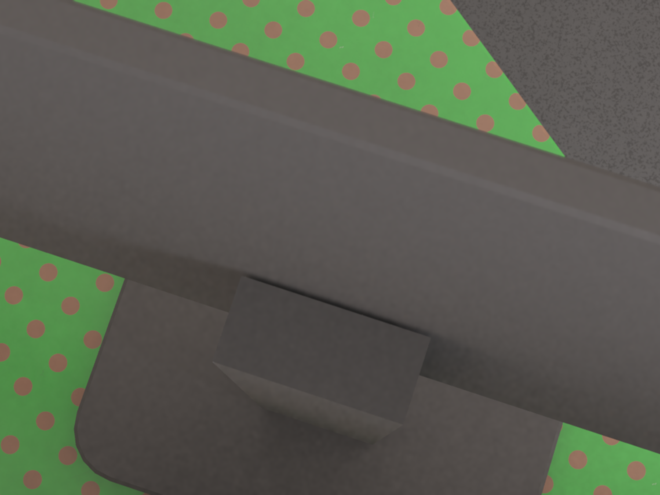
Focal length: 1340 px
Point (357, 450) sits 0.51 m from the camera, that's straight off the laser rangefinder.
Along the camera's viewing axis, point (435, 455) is 0.51 m out.
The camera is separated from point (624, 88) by 1.134 m.
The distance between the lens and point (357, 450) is 0.51 m.
